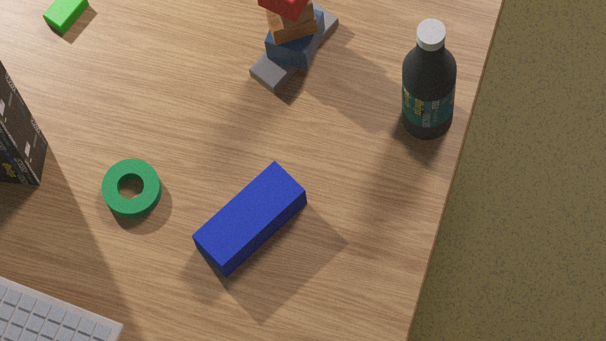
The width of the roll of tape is 0.07 metres.
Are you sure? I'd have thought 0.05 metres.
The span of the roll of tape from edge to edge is 0.07 metres.
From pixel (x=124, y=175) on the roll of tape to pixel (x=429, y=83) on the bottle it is 0.38 metres.
